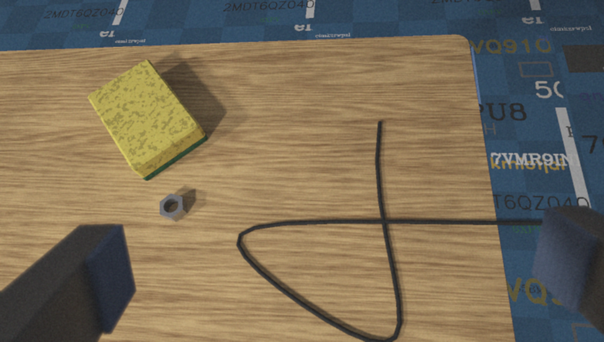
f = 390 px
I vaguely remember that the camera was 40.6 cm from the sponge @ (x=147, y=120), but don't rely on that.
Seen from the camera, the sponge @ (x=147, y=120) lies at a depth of 33.6 cm.
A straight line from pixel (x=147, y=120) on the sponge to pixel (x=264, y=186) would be 11.9 cm long.
